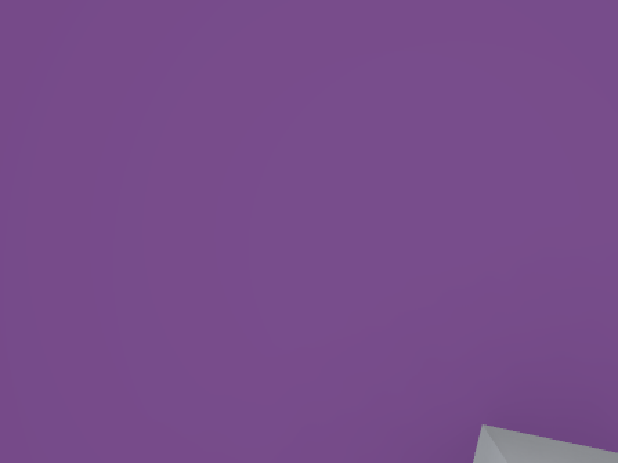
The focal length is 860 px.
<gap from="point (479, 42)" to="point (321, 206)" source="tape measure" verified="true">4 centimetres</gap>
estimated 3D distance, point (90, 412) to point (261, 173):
5 centimetres
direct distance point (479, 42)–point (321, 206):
4 centimetres
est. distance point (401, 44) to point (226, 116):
3 centimetres
